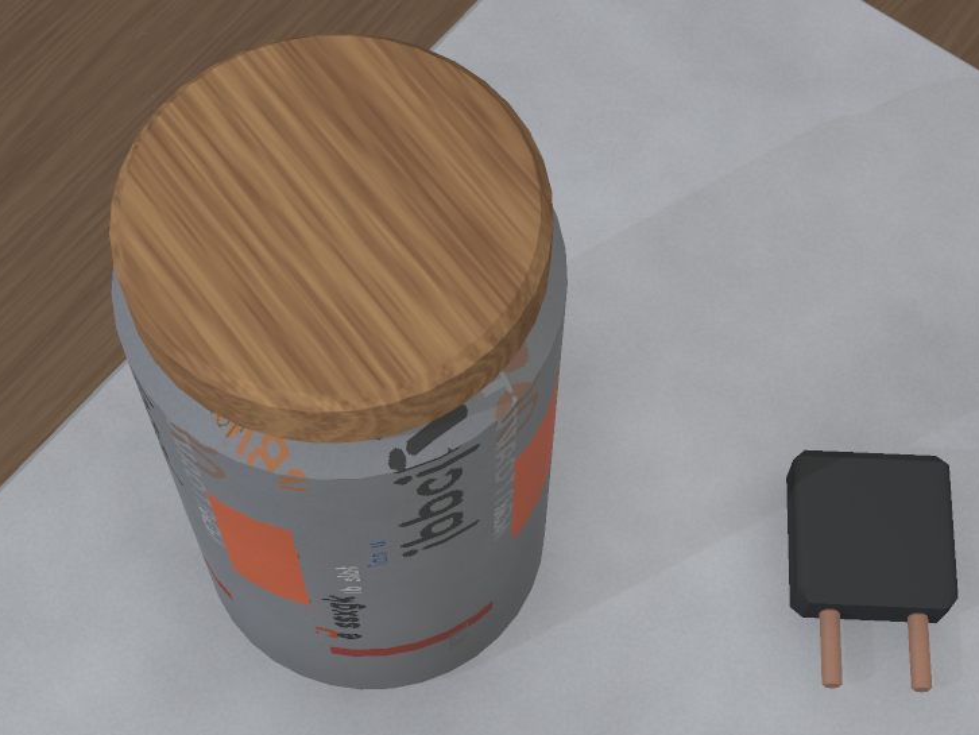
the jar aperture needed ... 7 centimeters.
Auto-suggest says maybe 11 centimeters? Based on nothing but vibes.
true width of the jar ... 7 centimeters.
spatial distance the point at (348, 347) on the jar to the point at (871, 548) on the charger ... 16.2 centimeters.
